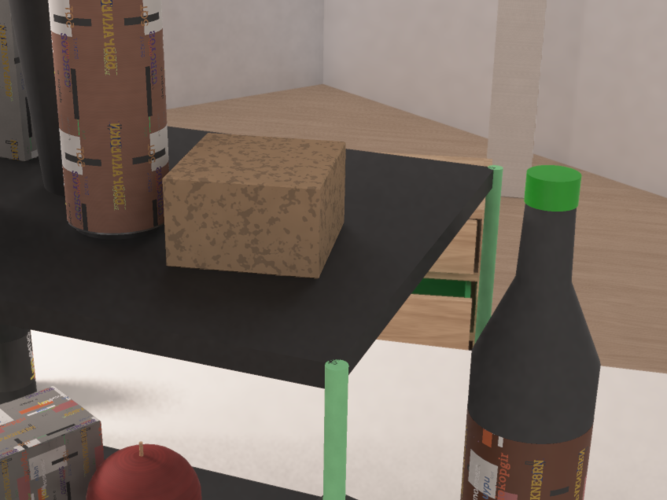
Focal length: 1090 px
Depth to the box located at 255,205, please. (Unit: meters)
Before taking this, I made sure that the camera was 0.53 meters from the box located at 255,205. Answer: 0.53 meters
